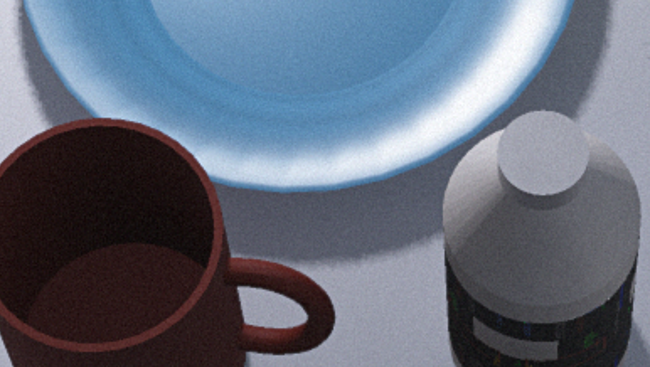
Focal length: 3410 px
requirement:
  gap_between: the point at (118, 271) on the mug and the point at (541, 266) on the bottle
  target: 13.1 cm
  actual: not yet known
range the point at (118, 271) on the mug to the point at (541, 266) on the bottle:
20.9 cm
